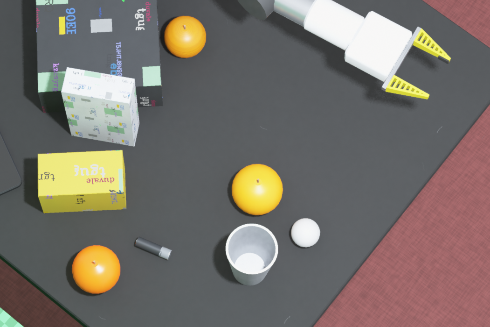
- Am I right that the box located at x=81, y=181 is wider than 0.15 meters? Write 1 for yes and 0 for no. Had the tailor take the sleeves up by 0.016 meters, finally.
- 0
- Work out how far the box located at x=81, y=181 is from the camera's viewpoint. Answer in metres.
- 2 meters
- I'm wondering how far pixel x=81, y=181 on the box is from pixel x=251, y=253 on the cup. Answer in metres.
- 0.26 meters
